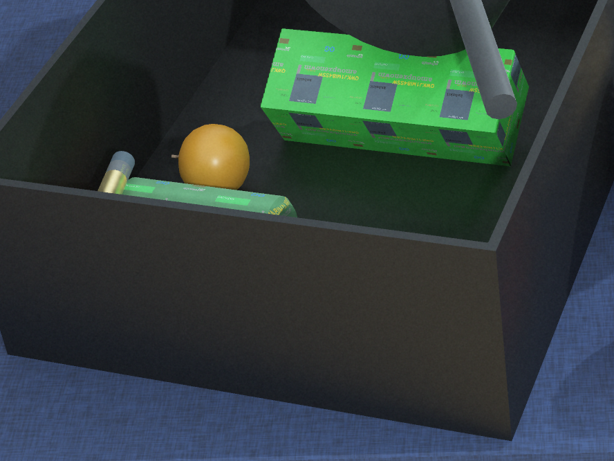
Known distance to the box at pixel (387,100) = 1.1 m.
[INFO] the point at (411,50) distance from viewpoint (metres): 1.1
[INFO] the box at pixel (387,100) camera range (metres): 1.1
